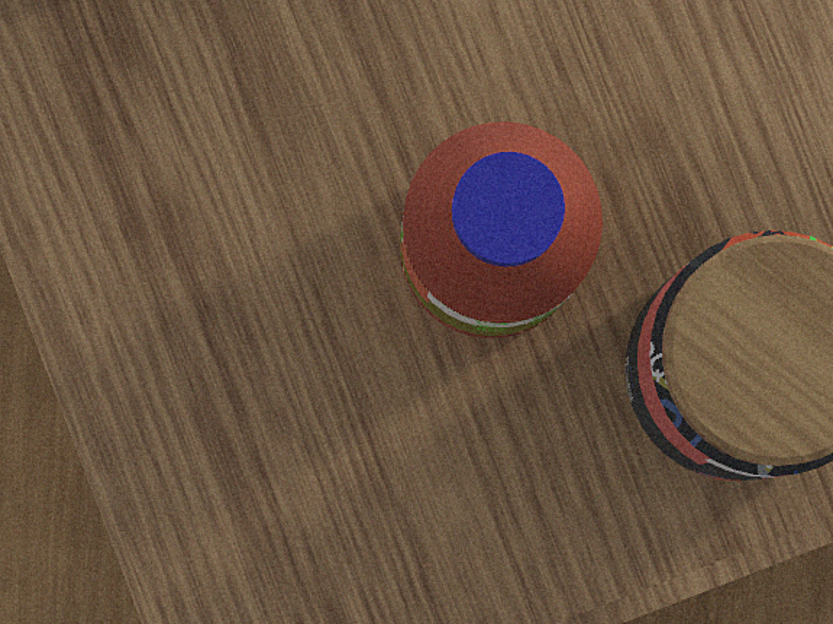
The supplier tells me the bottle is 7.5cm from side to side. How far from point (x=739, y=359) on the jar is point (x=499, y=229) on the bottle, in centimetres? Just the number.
10.3

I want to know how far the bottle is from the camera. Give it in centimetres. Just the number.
133.4

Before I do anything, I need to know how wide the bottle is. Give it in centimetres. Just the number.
7.5

